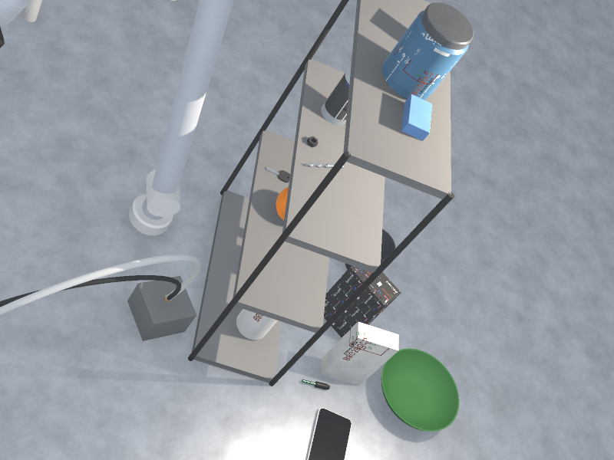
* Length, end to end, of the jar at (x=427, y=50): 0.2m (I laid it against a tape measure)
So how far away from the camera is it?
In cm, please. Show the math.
Physical span = 20.0 cm (your figure)
Edge pixels: (396, 93), (458, 11)
Apparent span = sqrt((458 - 396)^2 + (93 - 11)^2) = 103 px
Focal length ≈ 950 px
Distance = focal length * physical span / apparent span = 950 * 20.0 / 103 = 184.5 cm
